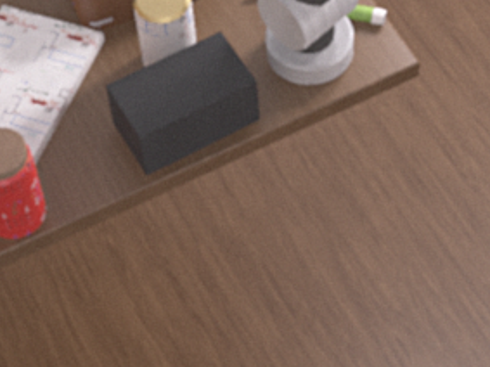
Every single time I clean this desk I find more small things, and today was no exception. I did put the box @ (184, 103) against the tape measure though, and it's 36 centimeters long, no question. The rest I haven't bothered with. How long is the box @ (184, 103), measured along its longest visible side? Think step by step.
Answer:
True size = 36.0 cm (from the question)
Answer: 36.0 cm
